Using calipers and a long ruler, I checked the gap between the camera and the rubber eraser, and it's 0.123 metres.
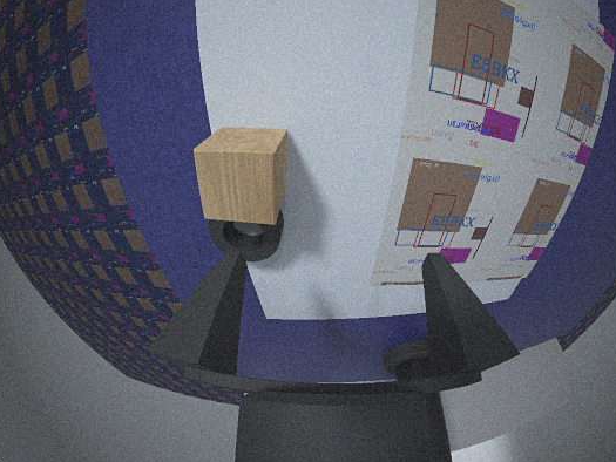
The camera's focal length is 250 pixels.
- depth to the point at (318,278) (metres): 0.236
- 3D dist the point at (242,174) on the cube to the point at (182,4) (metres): 0.124
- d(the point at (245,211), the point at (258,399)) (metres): 0.098
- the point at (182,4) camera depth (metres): 0.101
